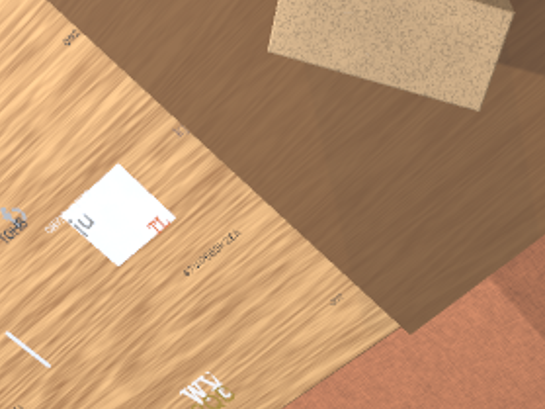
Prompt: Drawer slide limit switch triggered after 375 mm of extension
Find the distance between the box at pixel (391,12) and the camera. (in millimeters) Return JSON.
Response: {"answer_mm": 355}

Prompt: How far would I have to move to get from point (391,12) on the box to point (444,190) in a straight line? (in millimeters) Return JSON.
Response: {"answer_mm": 152}

